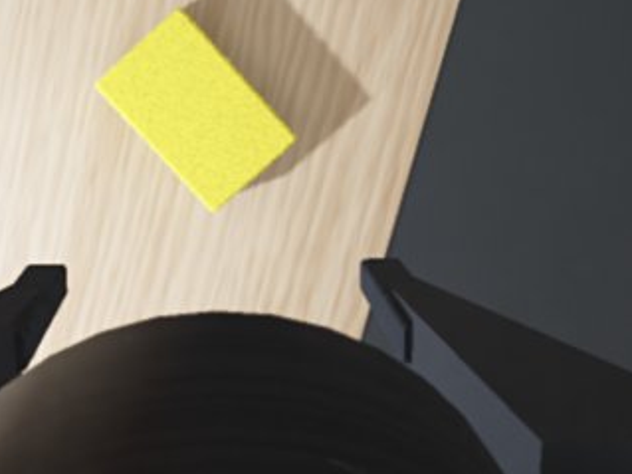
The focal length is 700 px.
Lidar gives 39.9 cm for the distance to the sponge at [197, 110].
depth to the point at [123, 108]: 39.2 cm
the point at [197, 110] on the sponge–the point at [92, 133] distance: 7.4 cm
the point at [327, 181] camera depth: 45.1 cm
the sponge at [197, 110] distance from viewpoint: 39.9 cm
